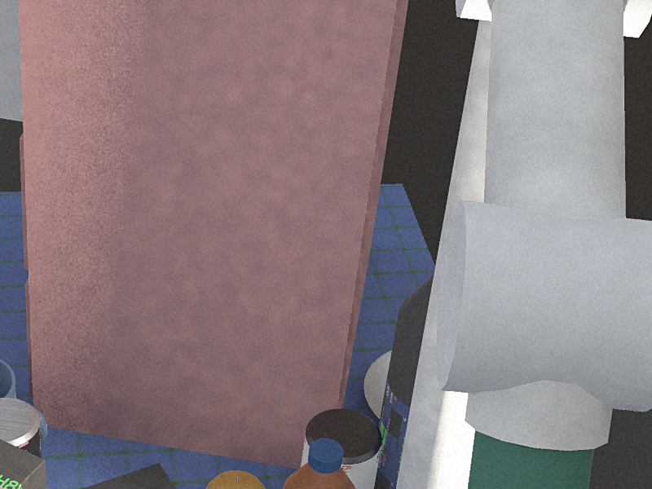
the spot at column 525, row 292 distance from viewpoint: 70cm.
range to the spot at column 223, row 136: 117.7cm.
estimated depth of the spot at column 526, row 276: 70.1cm.
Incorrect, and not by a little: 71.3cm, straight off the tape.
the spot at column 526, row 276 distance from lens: 71.3cm.
